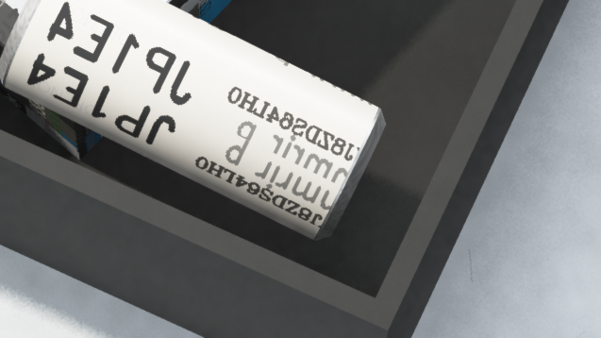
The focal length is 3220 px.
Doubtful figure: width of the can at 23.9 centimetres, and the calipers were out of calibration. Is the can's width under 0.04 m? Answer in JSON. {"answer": false}
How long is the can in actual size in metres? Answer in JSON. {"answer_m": 0.133}
